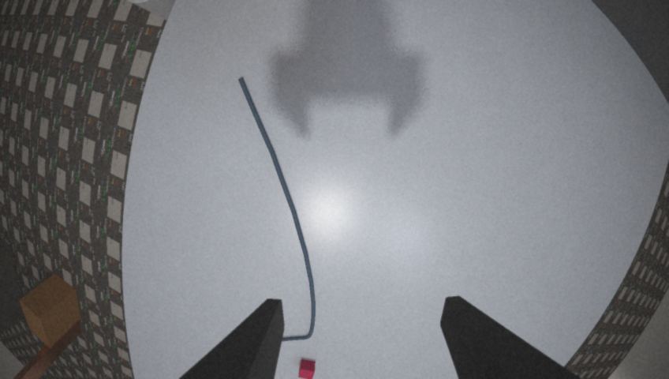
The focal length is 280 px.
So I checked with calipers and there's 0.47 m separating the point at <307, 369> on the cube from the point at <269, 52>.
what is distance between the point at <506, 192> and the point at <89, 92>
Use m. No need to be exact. Around 2.1 m.
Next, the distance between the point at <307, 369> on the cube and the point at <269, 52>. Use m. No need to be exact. 0.47 m.
